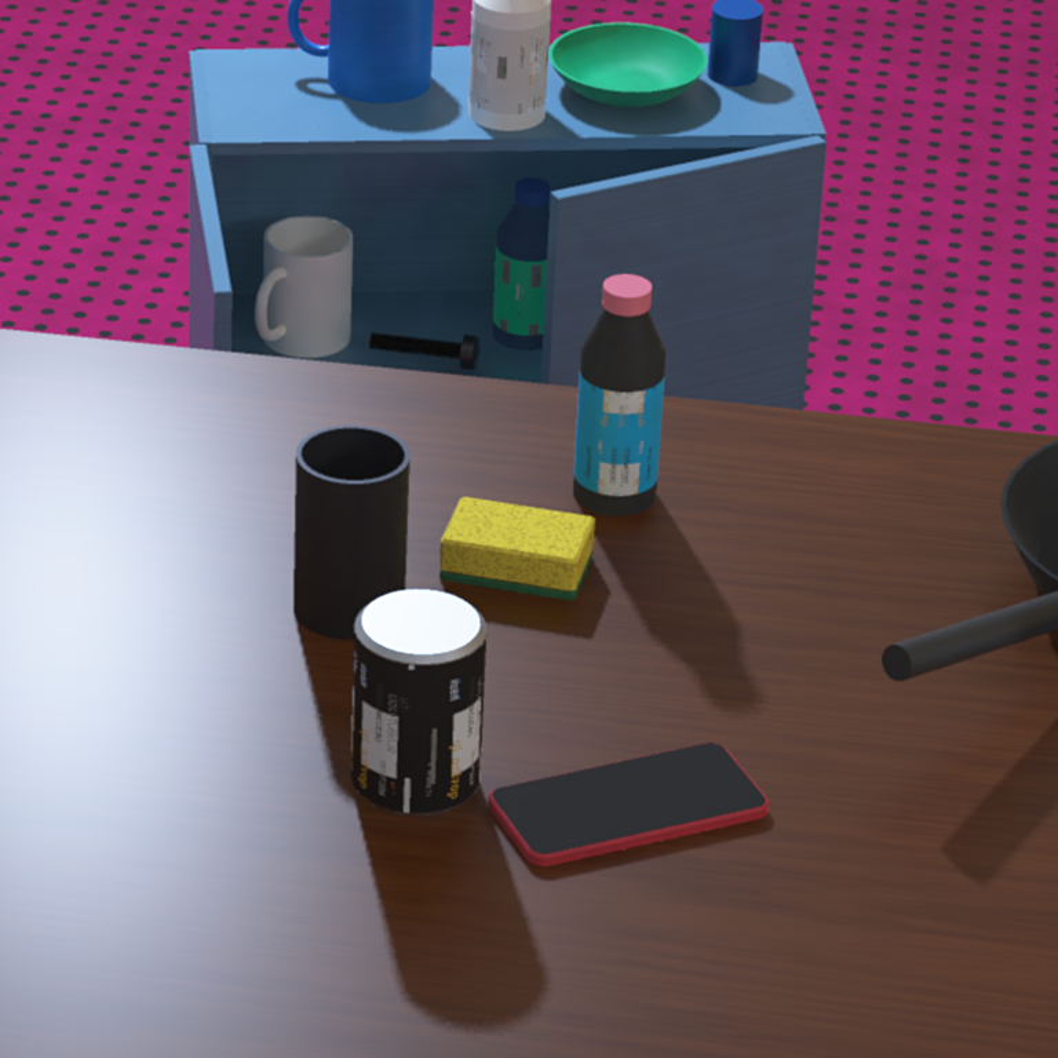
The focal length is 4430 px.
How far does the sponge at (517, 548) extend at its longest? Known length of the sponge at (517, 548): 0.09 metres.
0.09 metres
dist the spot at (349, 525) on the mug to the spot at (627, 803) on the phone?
Approx. 0.25 metres
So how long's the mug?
Approx. 0.13 metres
